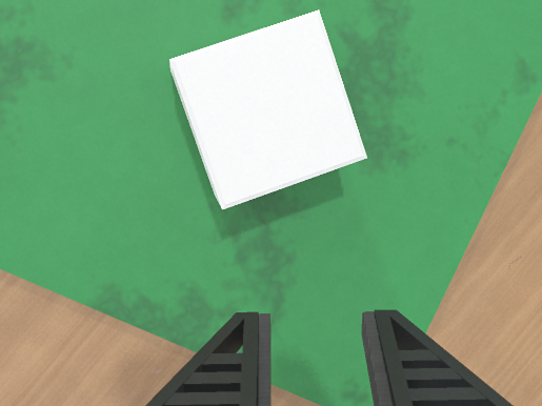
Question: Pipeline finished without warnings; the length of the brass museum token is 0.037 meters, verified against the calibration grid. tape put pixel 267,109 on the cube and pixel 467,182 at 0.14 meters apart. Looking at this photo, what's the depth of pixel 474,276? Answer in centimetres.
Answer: 40 centimetres.

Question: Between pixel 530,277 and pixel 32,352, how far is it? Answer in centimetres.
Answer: 27 centimetres.

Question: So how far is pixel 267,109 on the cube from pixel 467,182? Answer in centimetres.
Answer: 14 centimetres.

